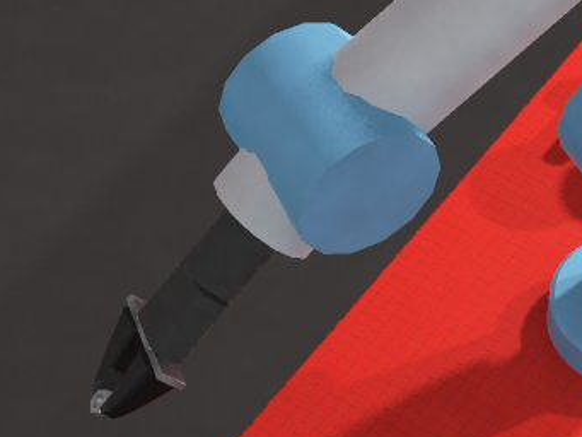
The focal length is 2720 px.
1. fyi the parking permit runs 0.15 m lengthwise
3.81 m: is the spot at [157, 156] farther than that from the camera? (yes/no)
no
